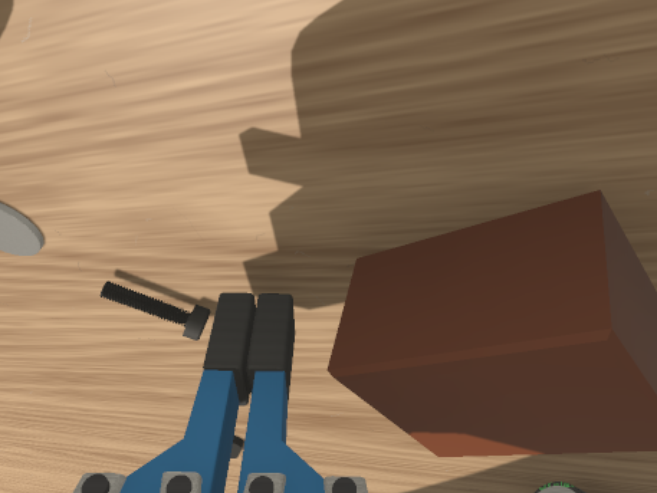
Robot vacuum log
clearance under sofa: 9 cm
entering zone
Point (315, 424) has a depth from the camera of 22 cm.
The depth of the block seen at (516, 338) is 9 cm.
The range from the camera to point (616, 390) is 9 cm.
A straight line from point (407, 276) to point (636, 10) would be 6 cm long.
